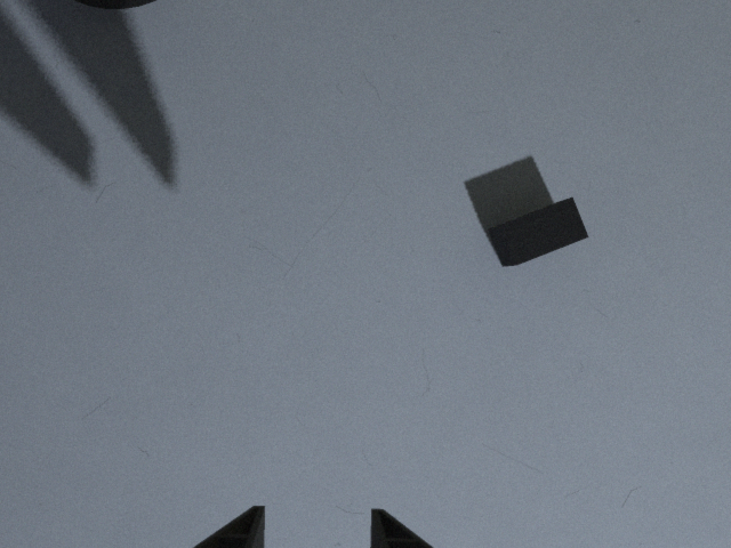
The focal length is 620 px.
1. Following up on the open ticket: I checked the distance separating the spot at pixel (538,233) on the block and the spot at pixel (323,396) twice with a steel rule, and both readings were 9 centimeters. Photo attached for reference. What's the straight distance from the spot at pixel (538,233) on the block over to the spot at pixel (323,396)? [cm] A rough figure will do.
9 centimeters.
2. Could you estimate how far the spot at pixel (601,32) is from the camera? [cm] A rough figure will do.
~22 centimeters.
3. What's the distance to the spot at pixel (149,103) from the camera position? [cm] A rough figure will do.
~21 centimeters.
